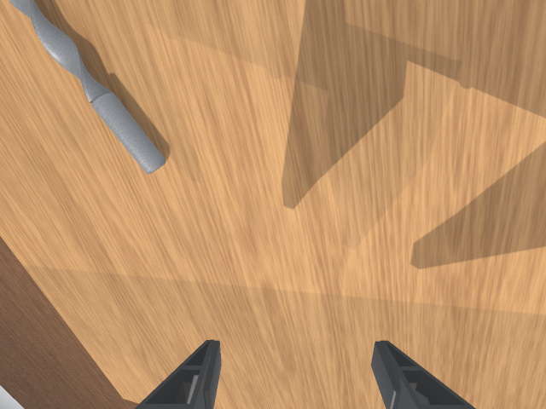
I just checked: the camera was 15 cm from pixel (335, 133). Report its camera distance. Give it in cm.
15
